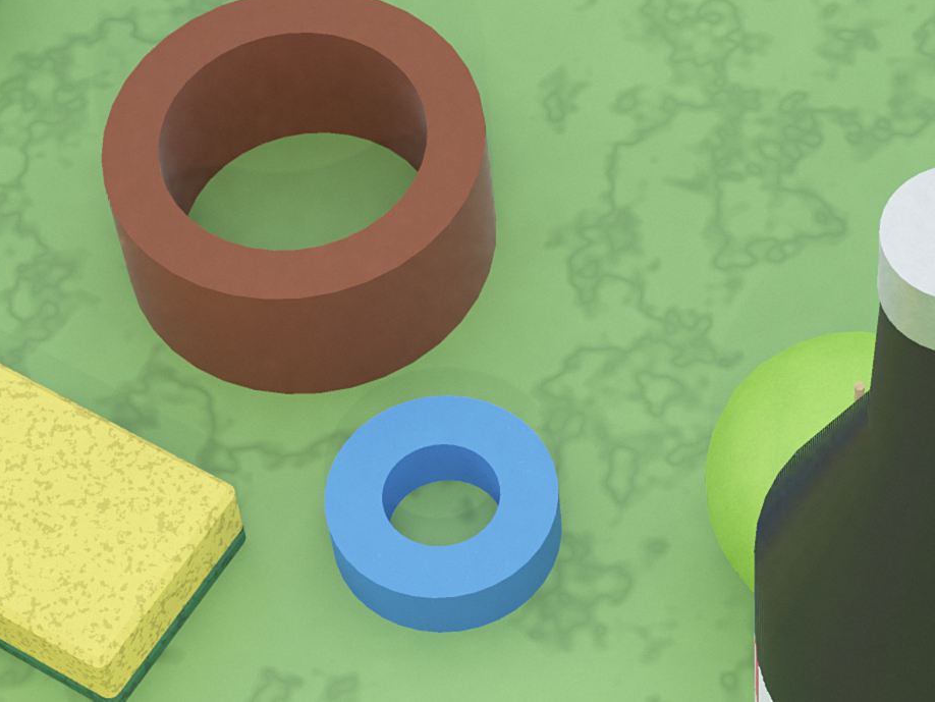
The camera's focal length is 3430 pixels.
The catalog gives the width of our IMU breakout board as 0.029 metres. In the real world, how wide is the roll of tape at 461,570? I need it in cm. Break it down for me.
Depth ≈ 91.9 cm
Endpoints: (331, 537), (557, 490)
Apparent size = √((557 - 331)² + (537 - 490)²) = 231 px
True size = depth × apparent size / focal length = 91.9 × 231 / 3430 = 6.2 cm
